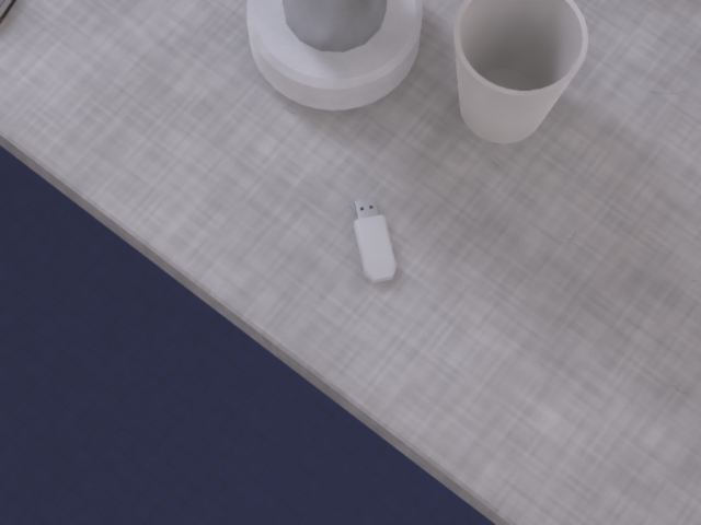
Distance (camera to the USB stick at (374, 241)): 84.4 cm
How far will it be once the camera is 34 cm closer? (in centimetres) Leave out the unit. 50.4
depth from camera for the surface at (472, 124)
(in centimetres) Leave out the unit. 86.8
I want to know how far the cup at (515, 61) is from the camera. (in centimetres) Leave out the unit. 88.3
